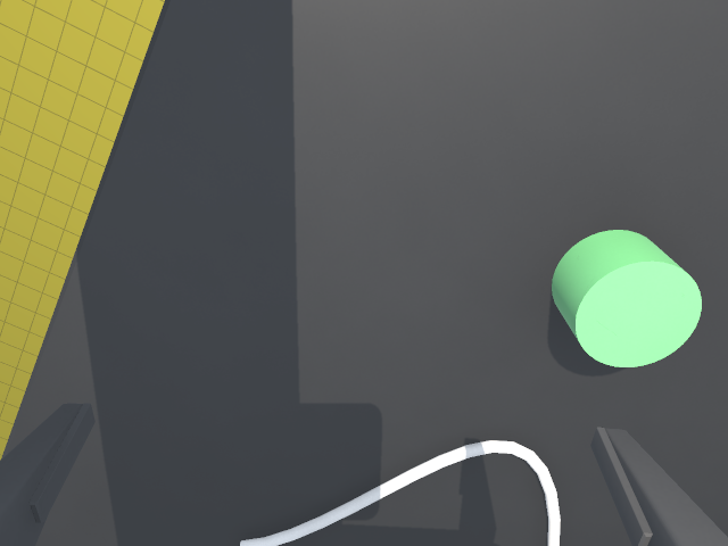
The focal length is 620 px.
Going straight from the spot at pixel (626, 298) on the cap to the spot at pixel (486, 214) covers 5.1 cm.
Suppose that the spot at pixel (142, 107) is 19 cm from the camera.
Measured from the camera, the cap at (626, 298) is 19.5 cm away.
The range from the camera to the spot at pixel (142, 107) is 19 cm.
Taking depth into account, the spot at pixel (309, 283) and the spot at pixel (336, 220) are 2.6 cm apart.
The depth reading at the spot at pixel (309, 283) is 21.8 cm.
